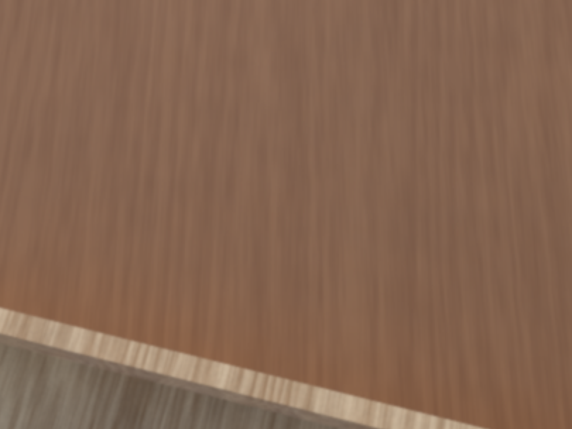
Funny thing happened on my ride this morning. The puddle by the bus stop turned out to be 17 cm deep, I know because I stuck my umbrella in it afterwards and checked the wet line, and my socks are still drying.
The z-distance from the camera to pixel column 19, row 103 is 18.6 cm.
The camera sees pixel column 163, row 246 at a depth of 17.8 cm.
